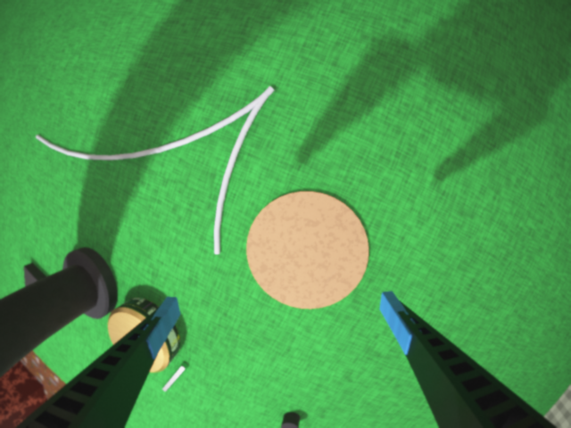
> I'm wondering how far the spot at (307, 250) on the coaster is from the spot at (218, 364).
17 centimetres
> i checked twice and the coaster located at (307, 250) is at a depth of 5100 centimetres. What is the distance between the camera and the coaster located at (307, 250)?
That 5100 centimetres doesn't fit this picture. I'd estimate 23.1 centimetres.
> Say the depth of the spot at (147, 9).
22.2 centimetres
